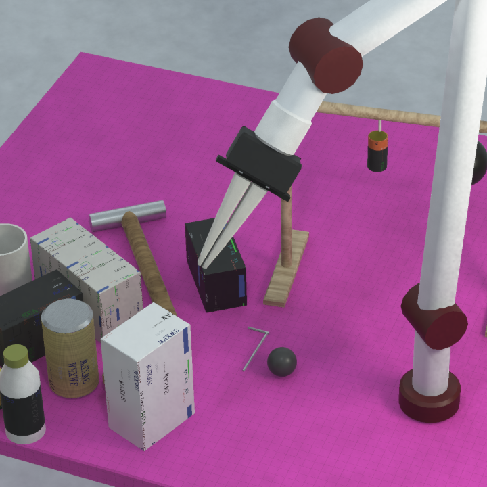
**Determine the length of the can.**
roughly 0.13 meters

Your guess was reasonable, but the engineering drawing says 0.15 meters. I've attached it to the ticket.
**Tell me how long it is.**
0.15 meters

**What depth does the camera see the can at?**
roughly 2.66 meters

